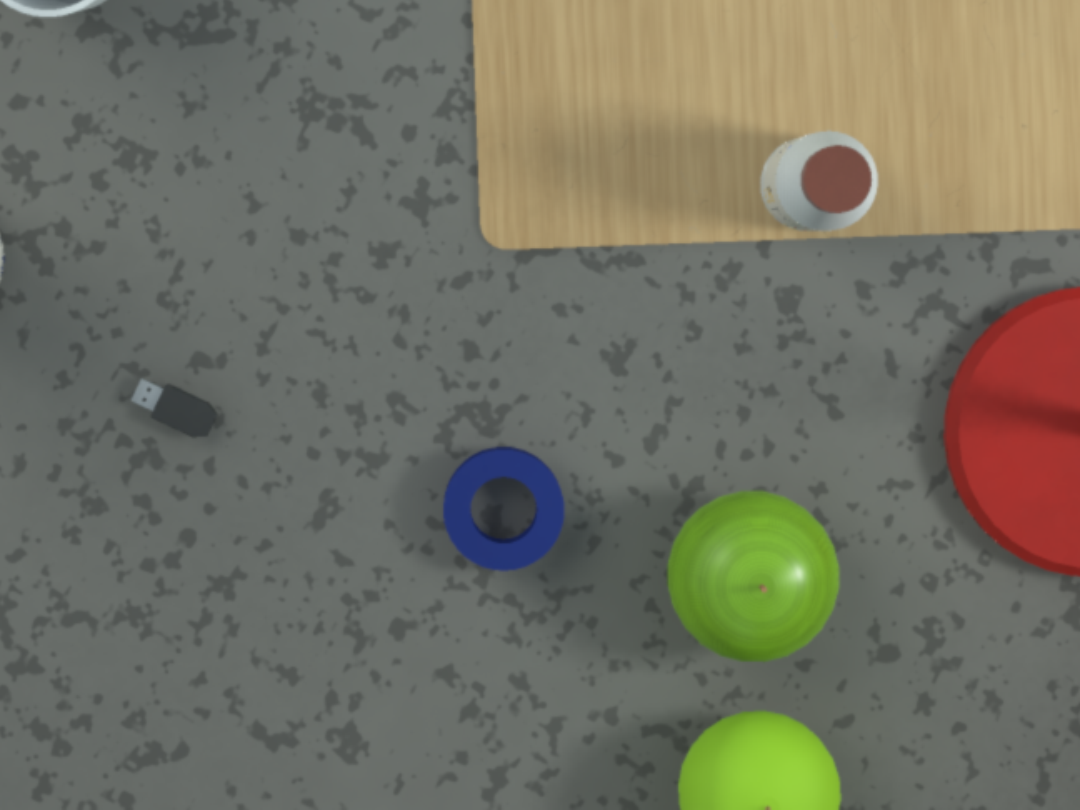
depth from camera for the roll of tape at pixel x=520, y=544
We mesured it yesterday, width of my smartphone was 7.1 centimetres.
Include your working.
Actual size ≈ 5.7 cm
Edges: (444, 508), (564, 508)
Size in pixels = 564 − 444 = 120 px
Focal length ≈ 2550 px
Depth = focal length × actual size ÷ size in pixels = 2550 × 5.7 ÷ 120 = 121.1 cm
